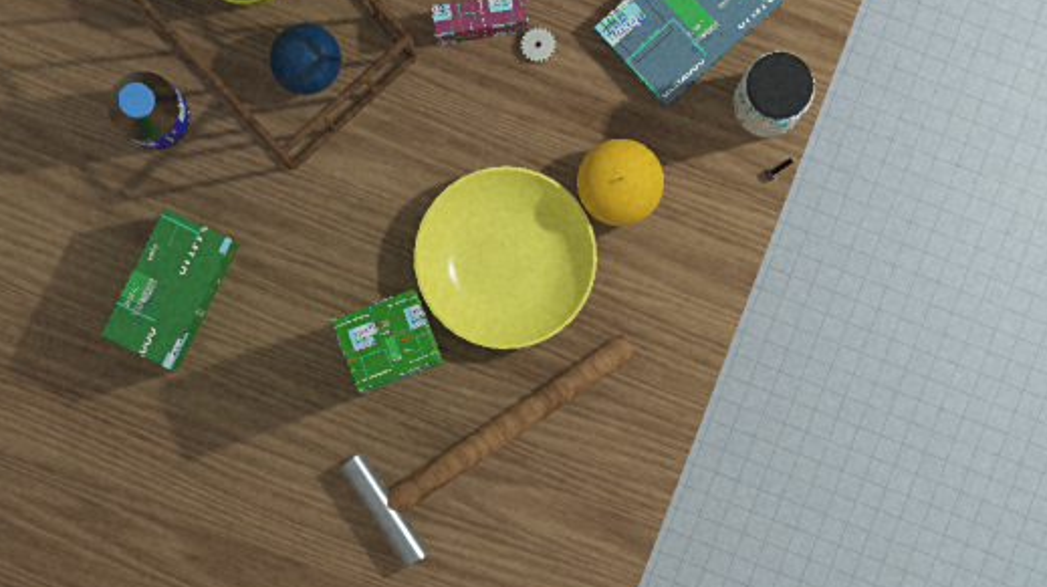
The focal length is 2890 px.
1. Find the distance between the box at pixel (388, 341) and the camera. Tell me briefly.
Roughly 2.53 m.
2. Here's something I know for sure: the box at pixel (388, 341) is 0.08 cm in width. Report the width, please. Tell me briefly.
0.08 cm can't be right. It looks like about 0.08 m.
